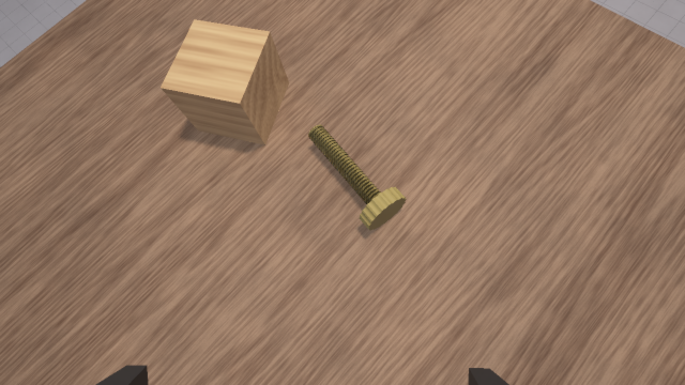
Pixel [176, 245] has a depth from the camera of 0.267 metres.
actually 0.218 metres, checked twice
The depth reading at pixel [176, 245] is 0.218 metres.
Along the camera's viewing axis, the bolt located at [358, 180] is 0.203 metres out.
